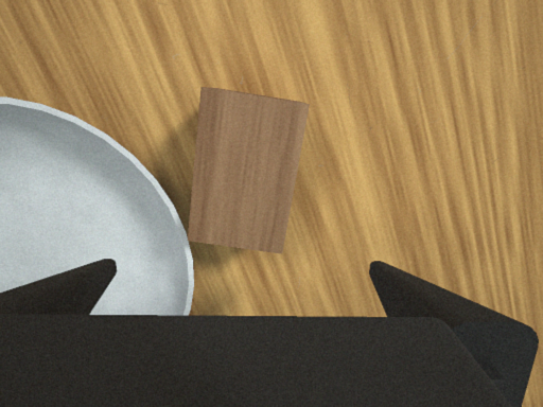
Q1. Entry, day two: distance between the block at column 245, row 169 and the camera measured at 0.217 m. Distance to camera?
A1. 0.217 m

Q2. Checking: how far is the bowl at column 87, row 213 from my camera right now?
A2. roughly 0.296 m

